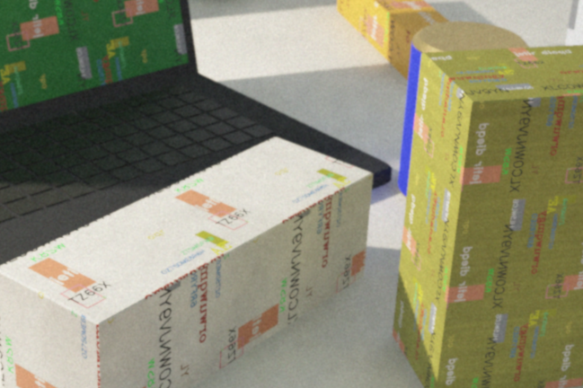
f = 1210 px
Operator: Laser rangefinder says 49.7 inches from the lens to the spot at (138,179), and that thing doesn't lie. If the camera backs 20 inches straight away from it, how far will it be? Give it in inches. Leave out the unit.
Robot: 69.7
